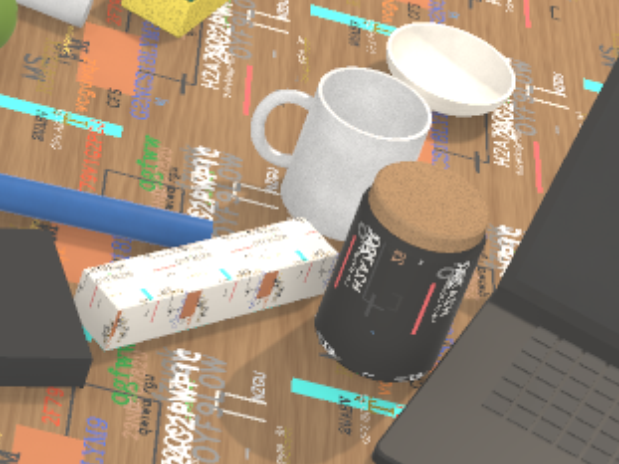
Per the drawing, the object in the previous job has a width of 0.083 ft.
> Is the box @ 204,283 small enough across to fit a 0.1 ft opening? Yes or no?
No
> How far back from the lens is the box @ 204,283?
Roughly 6.2 ft
